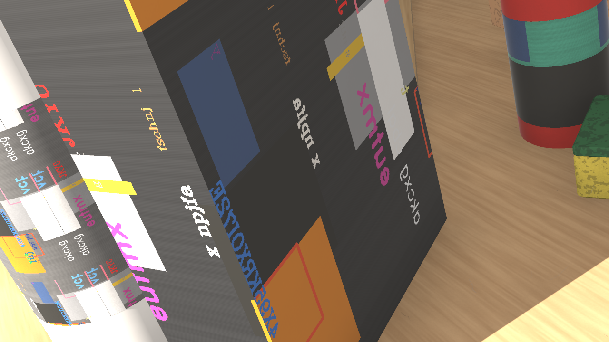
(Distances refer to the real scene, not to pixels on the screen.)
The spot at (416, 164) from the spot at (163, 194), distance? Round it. 0.16m.
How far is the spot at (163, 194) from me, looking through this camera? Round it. 0.25m.
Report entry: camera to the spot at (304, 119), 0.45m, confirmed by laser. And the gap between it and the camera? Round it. 0.45m.
